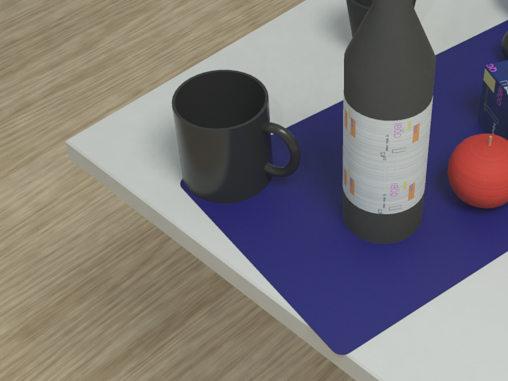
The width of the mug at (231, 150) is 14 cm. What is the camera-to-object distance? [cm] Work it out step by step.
Actual size ≈ 14.0 cm, as given
Opposite edges: (180, 161), (269, 109)
Apparent size = sqrt((269 - 180)^2 + (161 - 109)^2) = 103 px
Focal length ≈ 950 px
Distance = focal length * actual size / apparent size = 950 * 14.0 / 103 = 129.1 cm
